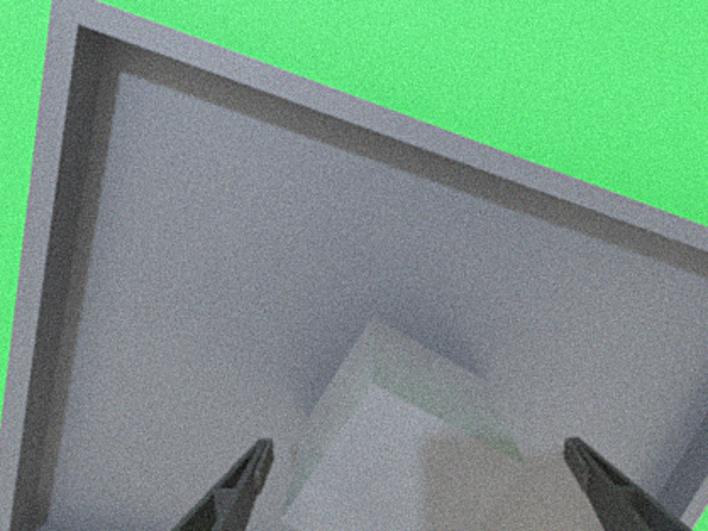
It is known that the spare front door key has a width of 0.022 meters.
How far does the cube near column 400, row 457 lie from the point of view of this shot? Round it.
0.13 meters

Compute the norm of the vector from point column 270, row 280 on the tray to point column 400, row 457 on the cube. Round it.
0.08 meters

